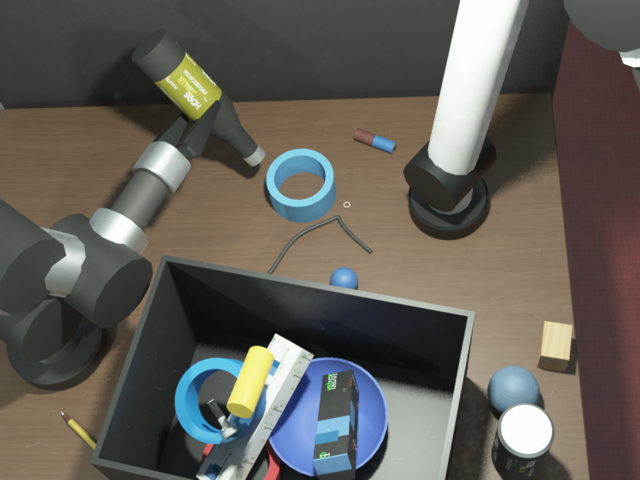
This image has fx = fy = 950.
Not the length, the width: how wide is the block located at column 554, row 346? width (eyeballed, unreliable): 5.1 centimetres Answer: Approximately 3.9 centimetres.
